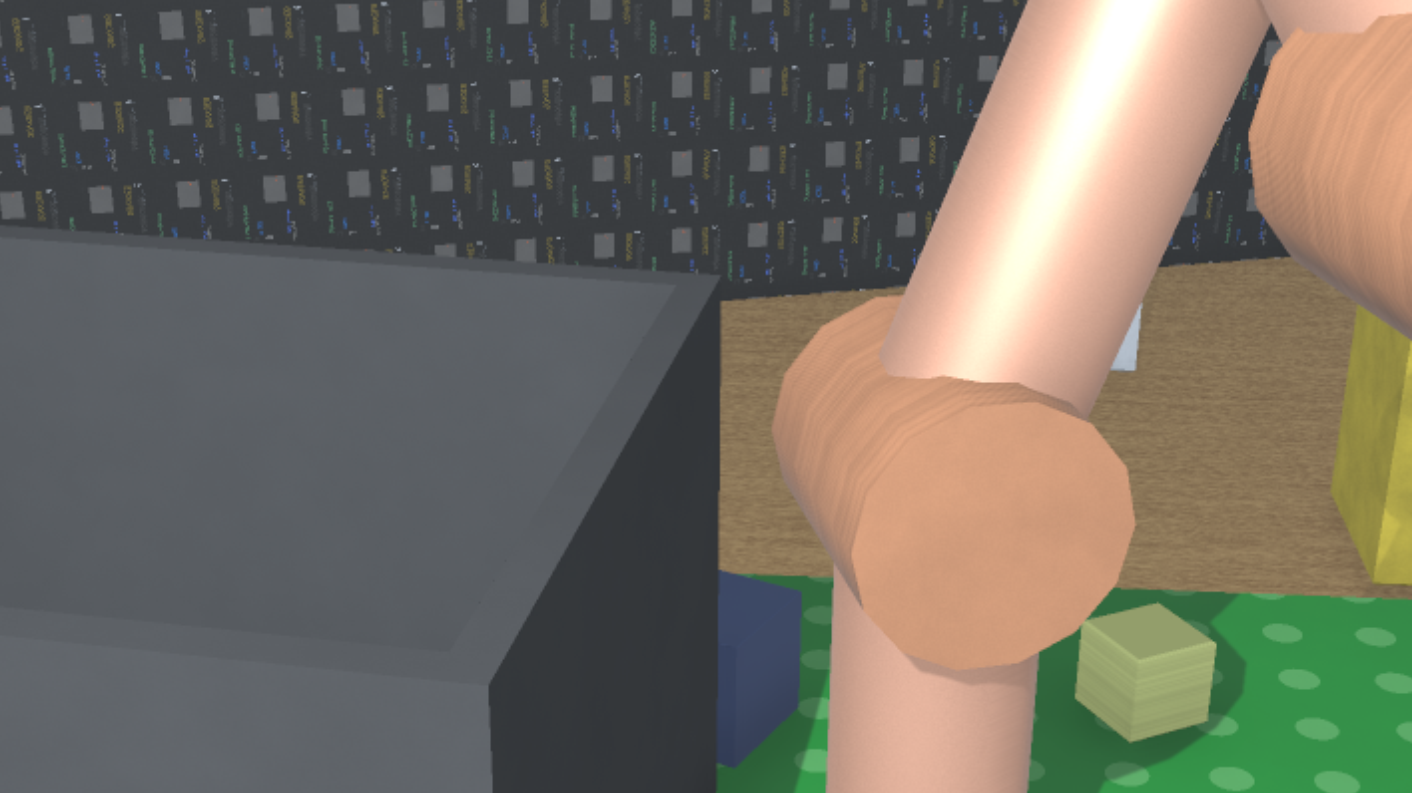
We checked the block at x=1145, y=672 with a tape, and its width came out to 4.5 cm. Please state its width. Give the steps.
Real span ≈ 4.5 cm (given)
No estimate is needed, so the answer is 4.5 cm.
